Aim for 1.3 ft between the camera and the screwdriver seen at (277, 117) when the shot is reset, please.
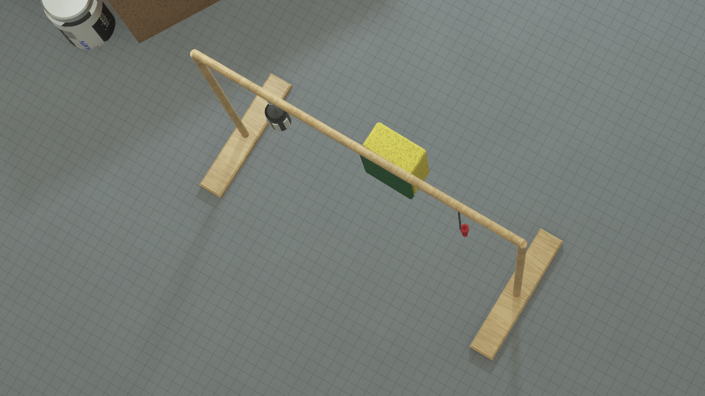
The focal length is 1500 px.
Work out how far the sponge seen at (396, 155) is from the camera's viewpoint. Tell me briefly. Around 4.8 ft.
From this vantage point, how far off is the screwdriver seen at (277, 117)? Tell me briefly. 5 ft or so.
